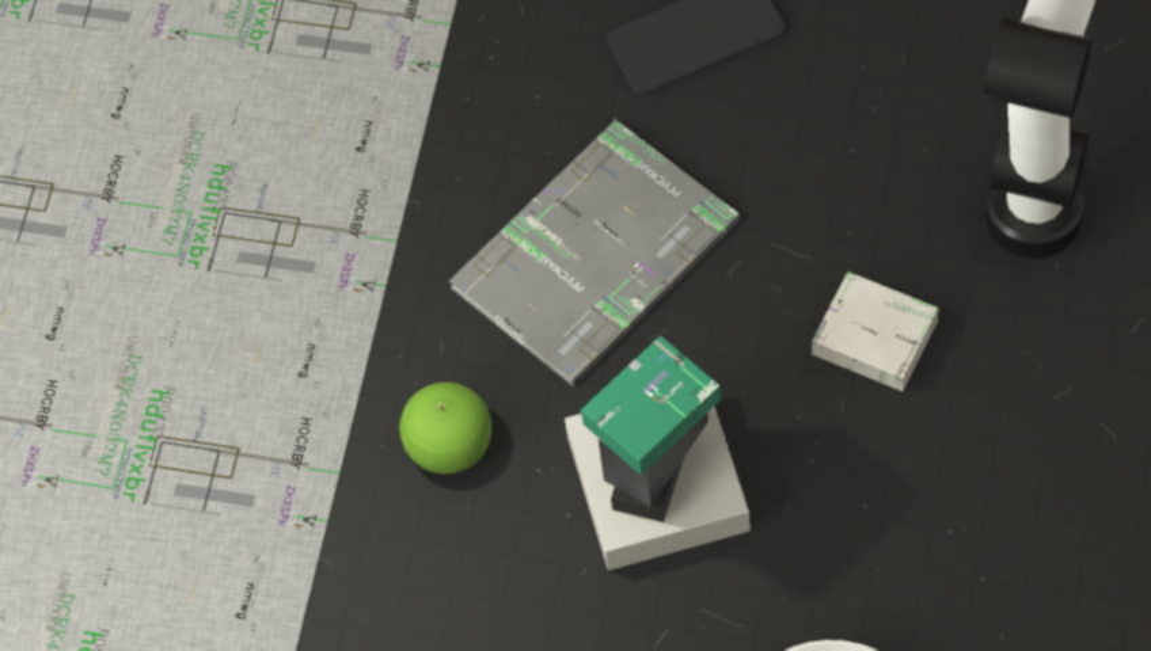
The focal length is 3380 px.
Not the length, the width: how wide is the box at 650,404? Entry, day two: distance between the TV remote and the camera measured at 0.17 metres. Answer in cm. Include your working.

Distance ≈ 265.5 cm
Opposite edges: (607, 446), (694, 363)
Span in the image = √((694 − 607)² + (446 − 363)²) = 120 px
True span = distance × span in the image / focal length = 265.5 × 120 / 3380 = 9.4 cm
